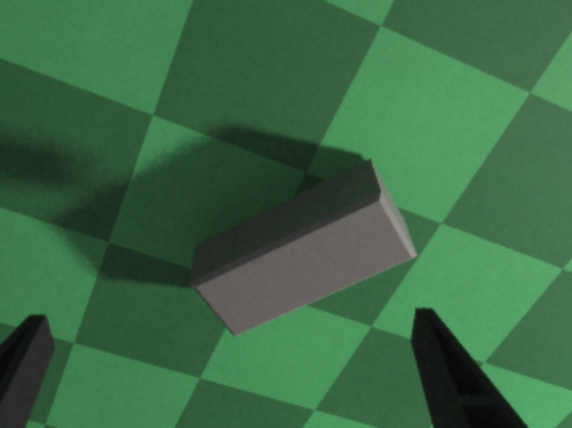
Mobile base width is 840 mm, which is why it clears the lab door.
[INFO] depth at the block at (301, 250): 161 mm
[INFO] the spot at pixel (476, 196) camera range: 178 mm
